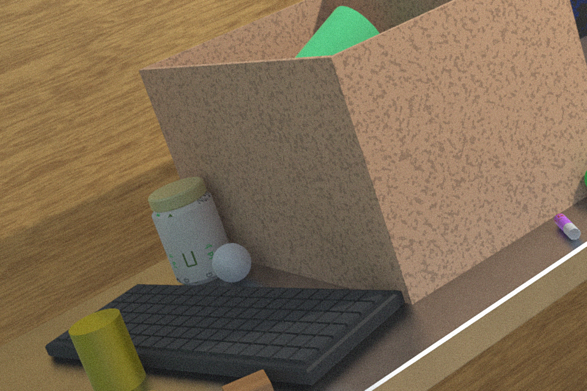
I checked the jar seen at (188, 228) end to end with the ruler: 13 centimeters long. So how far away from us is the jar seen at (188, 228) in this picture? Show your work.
Real size = 13.0 cm (as stated)
Endpoints: (172, 182), (209, 281)
Size in pixels = sqrt((209 - 172)**2 + (281 - 182)**2) = 106 px
Focal length ~ 1060 px
Depth = focal length * real size / size in pixels = 1060 * 13.0 / 106 = 130.0 cm
